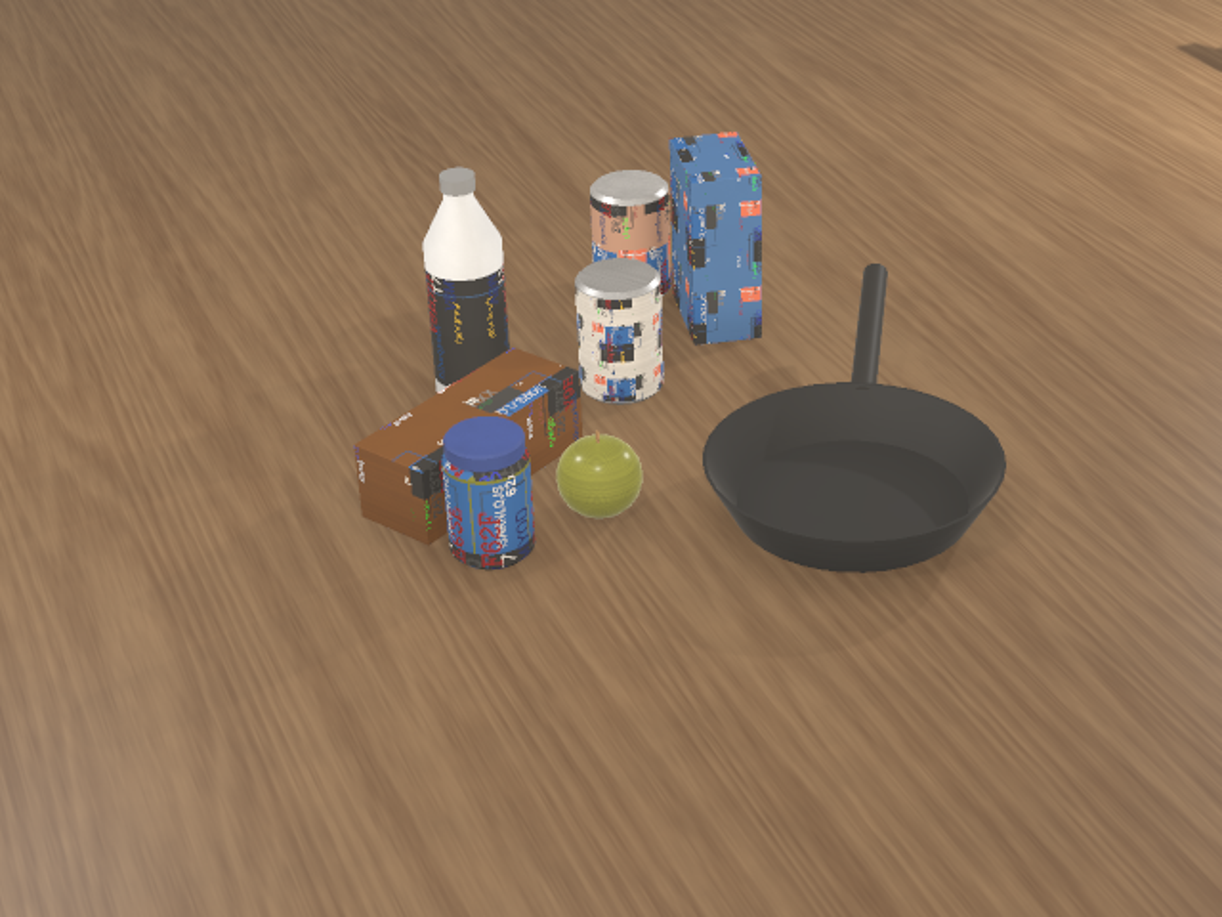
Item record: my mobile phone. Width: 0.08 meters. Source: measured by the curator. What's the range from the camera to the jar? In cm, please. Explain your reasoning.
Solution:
Physical span ≈ 6.6 cm
Opposite edges: (446, 495), (531, 489)
Span in the image = √((531 − 446)² + (495 − 489)²) = 85 px
Focal length ≈ 2140 px
Depth = focal length × physical span / span in the image = 2140 × 6.6 / 85 = 166.2 cm
